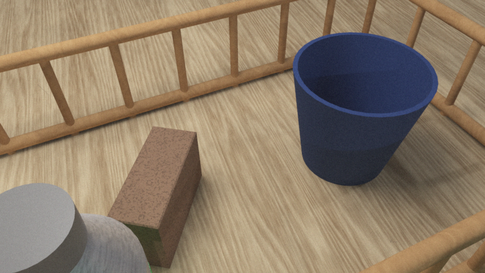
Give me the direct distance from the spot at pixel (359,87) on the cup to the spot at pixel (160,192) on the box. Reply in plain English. 165 mm
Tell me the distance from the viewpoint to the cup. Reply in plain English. About 293 mm.
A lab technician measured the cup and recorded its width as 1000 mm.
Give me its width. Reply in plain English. It looks closer to 82 mm, so I'd double-check that 1000 mm.
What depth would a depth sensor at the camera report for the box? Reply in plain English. That's 219 mm.
